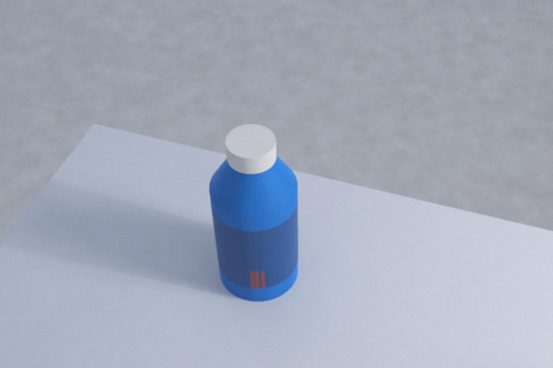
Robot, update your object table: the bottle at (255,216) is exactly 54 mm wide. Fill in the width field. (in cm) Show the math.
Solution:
Physical size = 5.4 cm (as stated)
There's nothing to calculate: the width is 5.4 cm.
